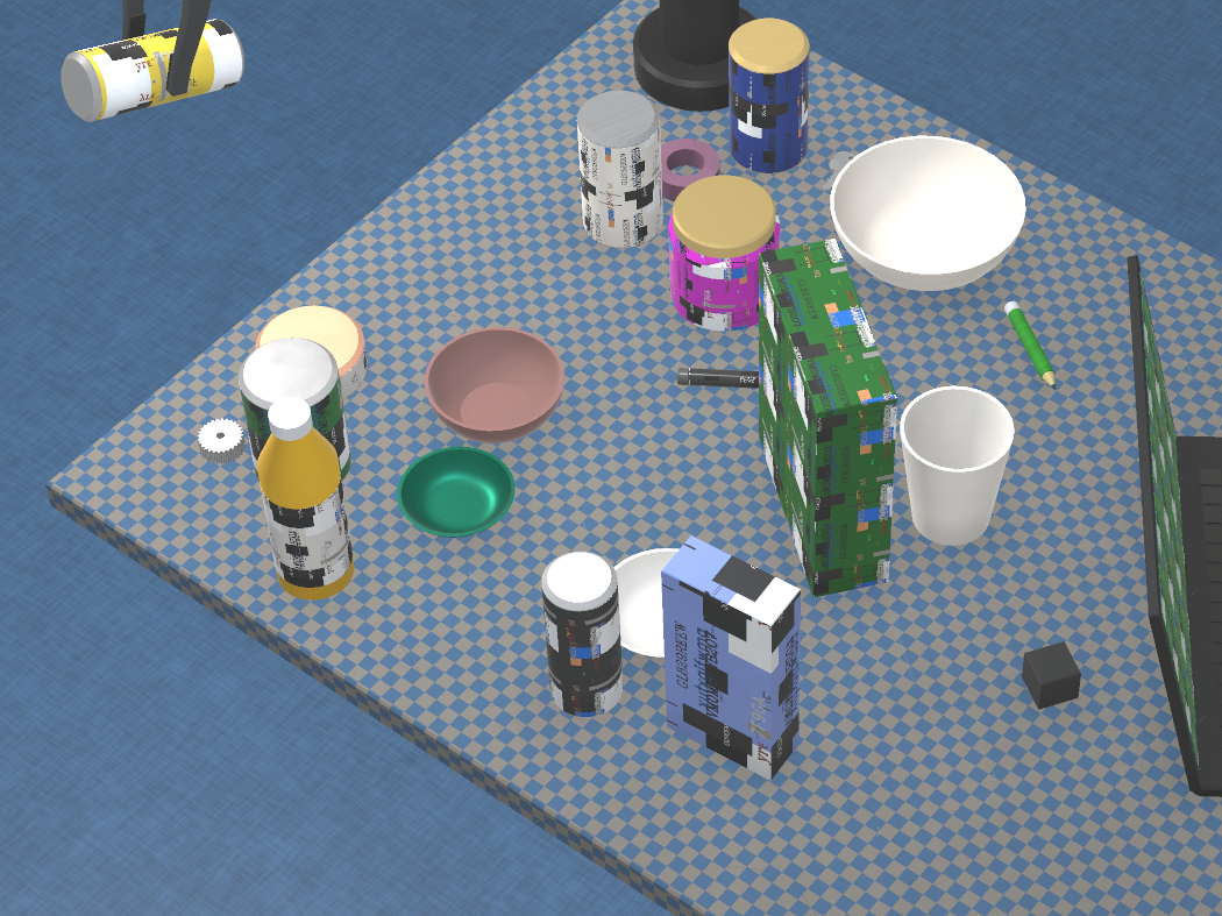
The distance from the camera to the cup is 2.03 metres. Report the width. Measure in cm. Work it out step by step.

Distance = 203.0 cm, as given
Endpoints: (906, 466), (1004, 466)
Apparent span = 1004 − 906 = 98 px
Focal length ≈ 3240 px
True span = distance × apparent span ÷ focal length = 203.0 × 98 ÷ 3240 = 6.1 cm
